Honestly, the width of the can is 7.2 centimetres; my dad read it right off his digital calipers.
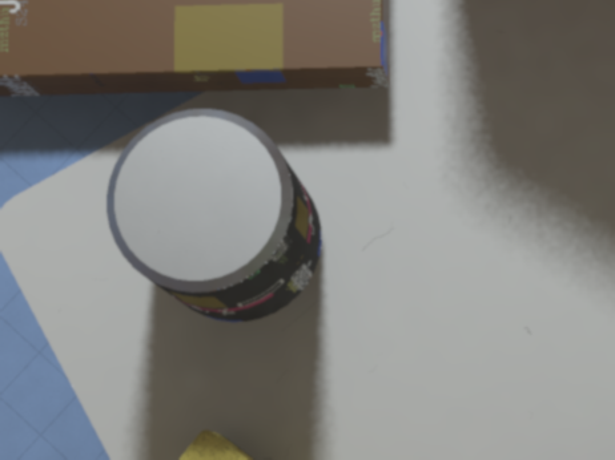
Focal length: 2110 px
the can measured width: 7.2 centimetres
